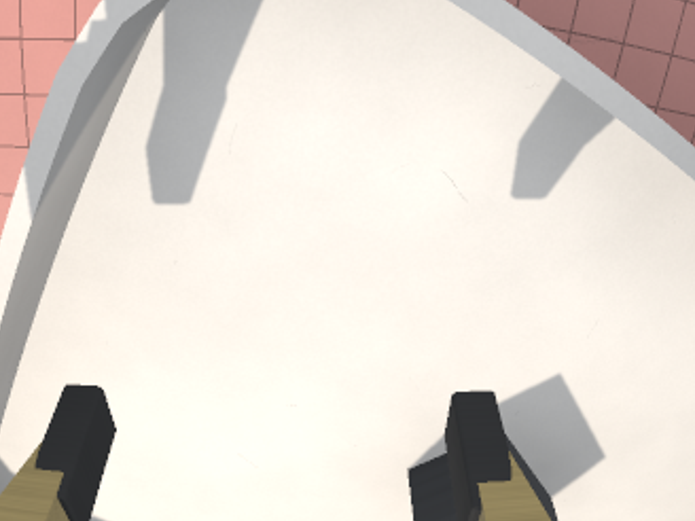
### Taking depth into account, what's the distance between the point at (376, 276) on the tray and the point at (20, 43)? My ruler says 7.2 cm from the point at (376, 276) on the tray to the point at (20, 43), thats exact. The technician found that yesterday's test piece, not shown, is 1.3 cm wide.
7.2 cm

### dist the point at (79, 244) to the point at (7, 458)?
7.2 cm

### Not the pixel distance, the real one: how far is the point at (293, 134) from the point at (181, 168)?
1.9 cm

